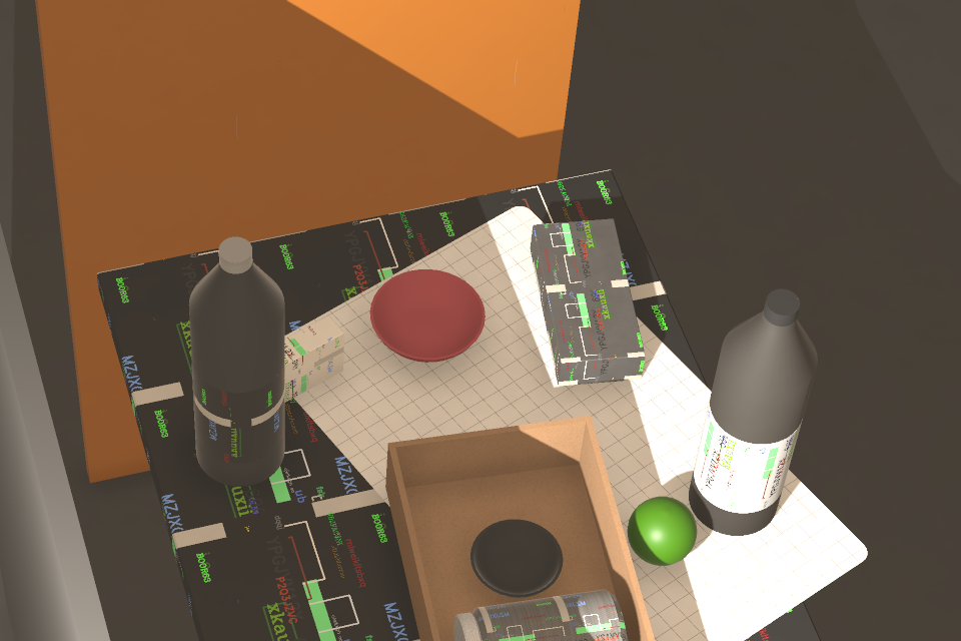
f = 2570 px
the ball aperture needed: 0.07 metres
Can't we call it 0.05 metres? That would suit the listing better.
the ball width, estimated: 0.07 metres
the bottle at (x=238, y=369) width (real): 0.09 metres
